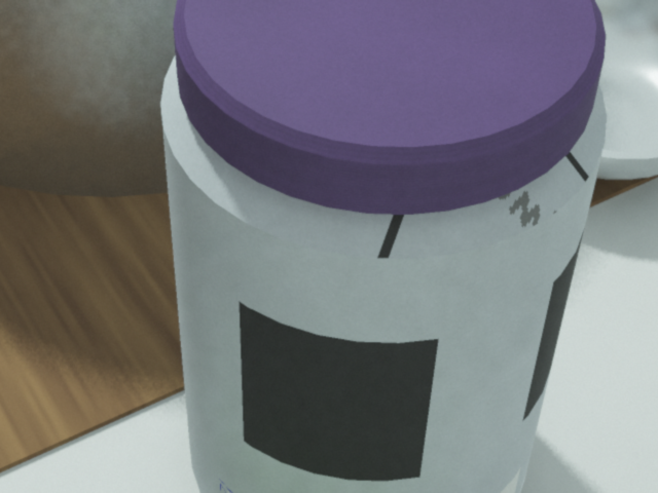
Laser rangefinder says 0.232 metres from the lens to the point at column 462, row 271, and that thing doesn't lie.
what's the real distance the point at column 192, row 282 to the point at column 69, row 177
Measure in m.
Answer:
0.145 meters
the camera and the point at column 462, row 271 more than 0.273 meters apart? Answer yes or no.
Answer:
no
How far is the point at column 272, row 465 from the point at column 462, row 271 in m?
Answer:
0.073 meters
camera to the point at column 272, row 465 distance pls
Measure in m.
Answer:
0.28 meters
